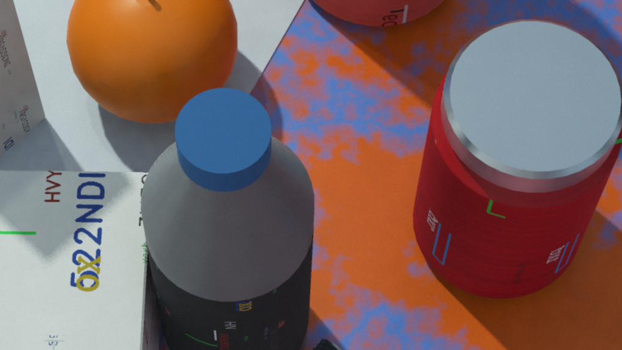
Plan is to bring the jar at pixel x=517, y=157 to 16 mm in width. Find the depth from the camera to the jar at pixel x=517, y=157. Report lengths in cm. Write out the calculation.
Real size ≈ 6.9 cm
Edges: (429, 121), (600, 195)
Size in pixels = √((600 - 429)² + (195 - 121)²) = 186 px
Focal length ≈ 1610 px
Depth = focal length × real size / size in pixels = 1610 × 6.9 / 186 = 59.7 cm
